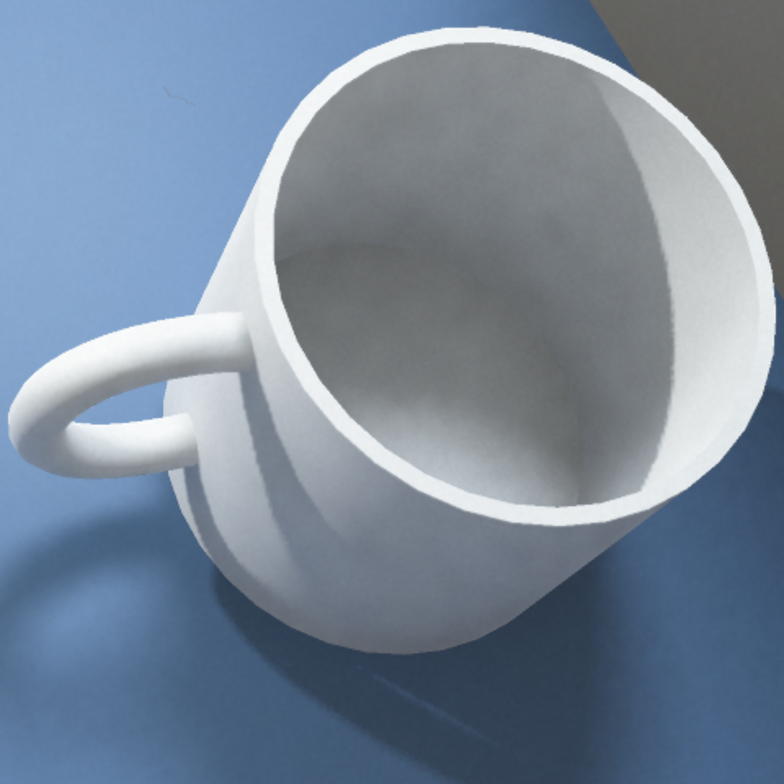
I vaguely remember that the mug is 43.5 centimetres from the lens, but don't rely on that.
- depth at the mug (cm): 38.7
